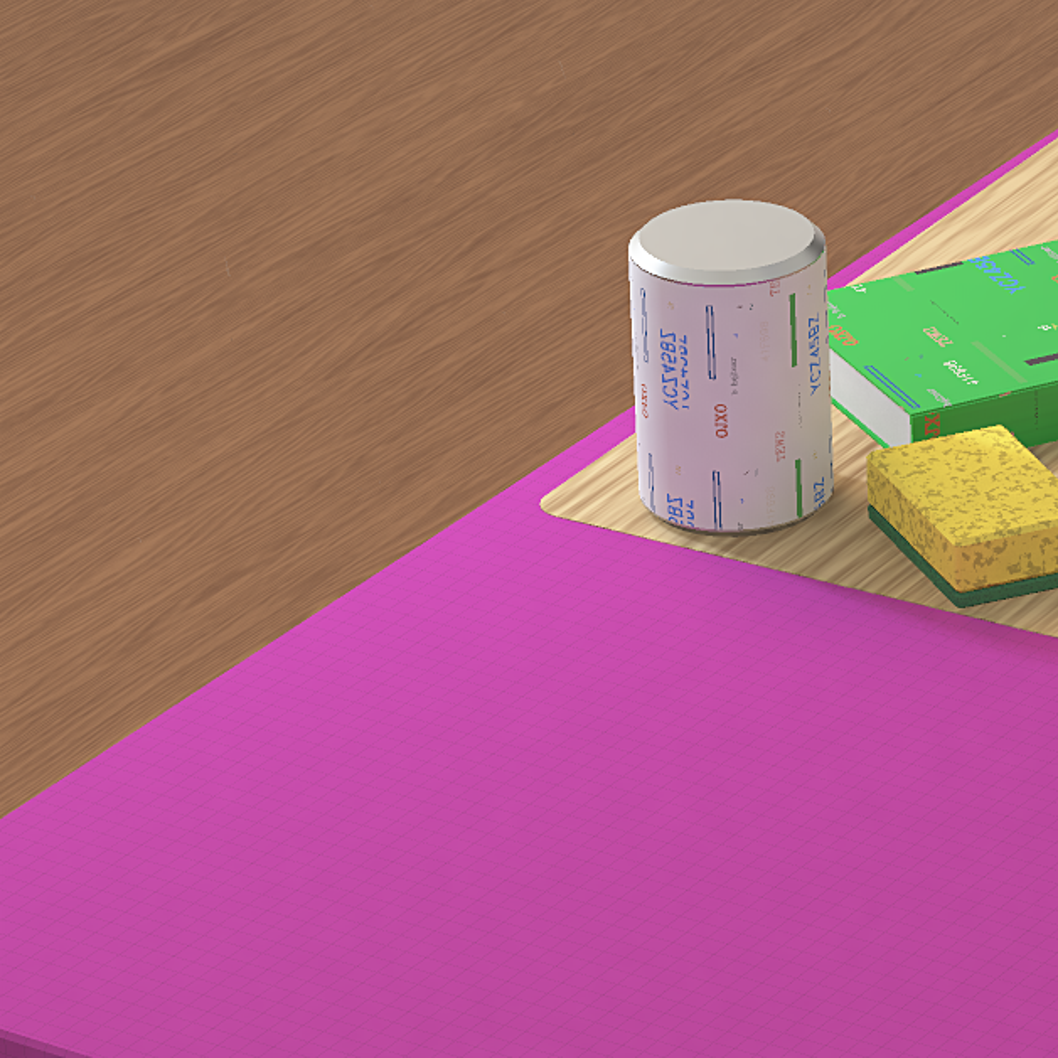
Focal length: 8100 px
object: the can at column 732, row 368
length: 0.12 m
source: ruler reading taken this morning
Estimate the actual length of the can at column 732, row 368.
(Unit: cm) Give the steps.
Actual span ≈ 12.0 cm, as given
There's nothing to calculate: the length is 12.0 cm.
